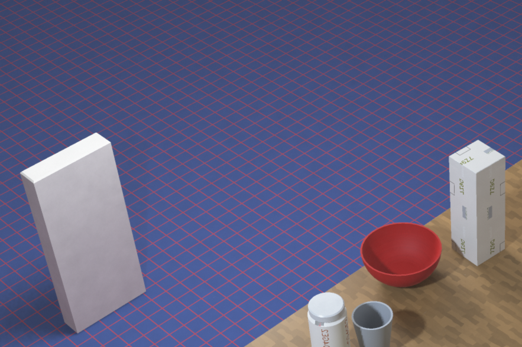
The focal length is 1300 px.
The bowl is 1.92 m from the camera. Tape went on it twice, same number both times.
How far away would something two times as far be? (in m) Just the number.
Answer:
3.84
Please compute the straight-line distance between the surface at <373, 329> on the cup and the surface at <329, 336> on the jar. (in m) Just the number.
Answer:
0.07
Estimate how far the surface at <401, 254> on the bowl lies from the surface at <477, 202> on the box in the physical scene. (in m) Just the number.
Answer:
0.16
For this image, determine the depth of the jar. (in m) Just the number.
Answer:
1.68
